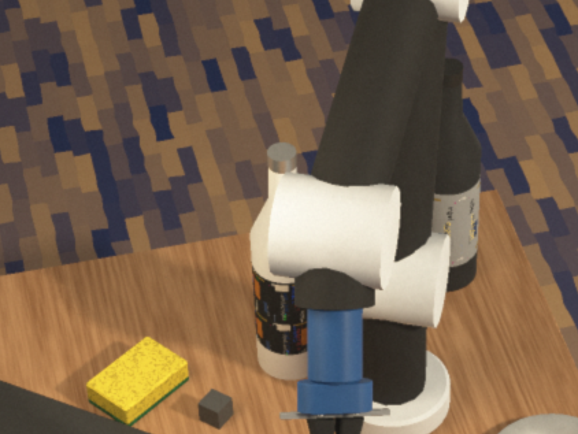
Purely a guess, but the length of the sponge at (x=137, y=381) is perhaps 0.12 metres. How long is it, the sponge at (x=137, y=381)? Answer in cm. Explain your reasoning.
Depth: about 232.1 cm
Edges: (102, 410), (173, 352)
Apparent span = sqrt((173 - 102)^2 + (410 - 352)^2) = 92 px
Focal length: about 2110 px
Actual span = depth * apparent span / focal length = 232.1 * 92 / 2110 = 10.1 cm
